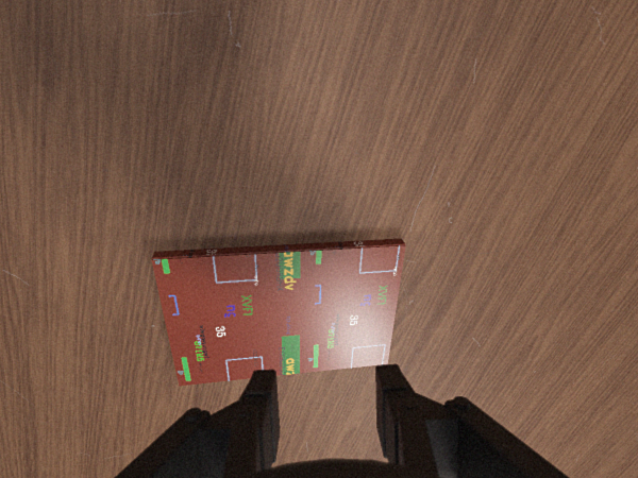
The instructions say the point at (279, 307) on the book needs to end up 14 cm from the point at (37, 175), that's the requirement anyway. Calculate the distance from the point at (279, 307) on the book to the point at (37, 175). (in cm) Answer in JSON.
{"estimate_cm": 16.9}
